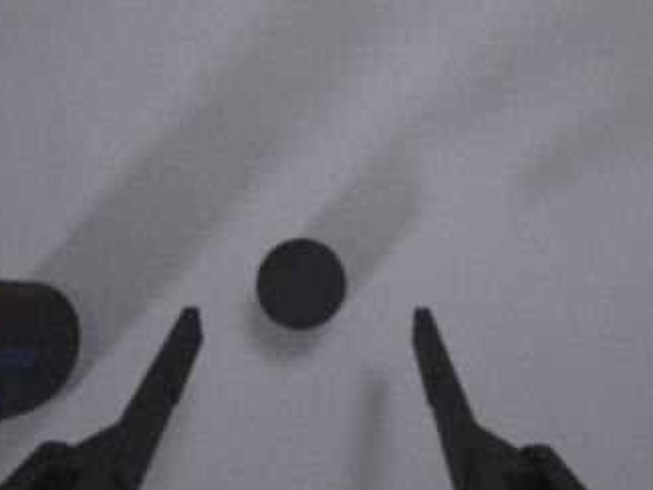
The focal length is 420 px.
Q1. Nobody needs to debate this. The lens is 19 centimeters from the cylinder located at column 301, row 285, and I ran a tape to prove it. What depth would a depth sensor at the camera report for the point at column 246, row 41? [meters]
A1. 0.239

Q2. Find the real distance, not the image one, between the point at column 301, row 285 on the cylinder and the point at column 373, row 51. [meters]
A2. 0.142

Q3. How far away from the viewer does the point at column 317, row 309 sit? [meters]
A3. 0.188

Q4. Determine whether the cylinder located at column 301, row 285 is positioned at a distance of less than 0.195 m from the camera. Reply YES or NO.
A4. YES

